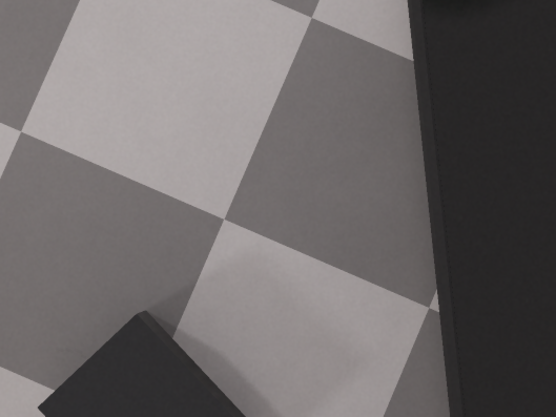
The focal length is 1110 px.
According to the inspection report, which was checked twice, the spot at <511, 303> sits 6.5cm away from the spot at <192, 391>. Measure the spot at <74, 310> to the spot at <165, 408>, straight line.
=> It comes to 3.2cm.
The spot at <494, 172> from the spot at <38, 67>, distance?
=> I get 9.5cm.
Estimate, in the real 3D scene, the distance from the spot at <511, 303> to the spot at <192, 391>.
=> I get 6.5cm.
